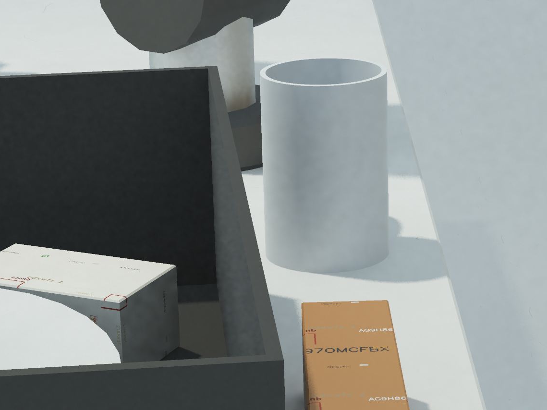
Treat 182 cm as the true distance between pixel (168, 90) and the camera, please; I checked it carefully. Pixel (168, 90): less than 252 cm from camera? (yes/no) yes
